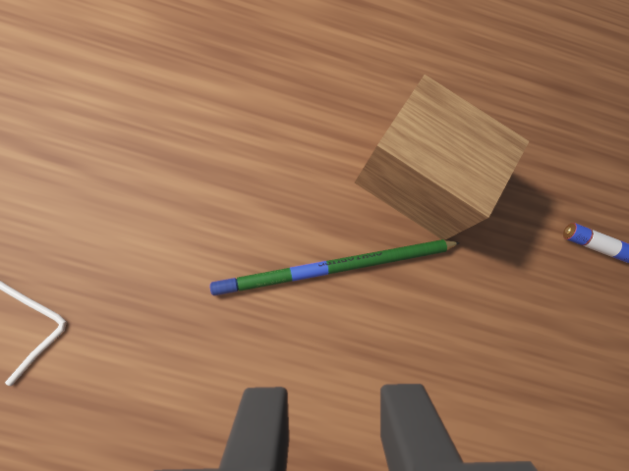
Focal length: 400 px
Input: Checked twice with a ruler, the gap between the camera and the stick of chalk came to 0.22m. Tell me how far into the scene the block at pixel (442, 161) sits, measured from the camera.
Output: 0.188m
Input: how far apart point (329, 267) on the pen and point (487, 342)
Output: 0.096m
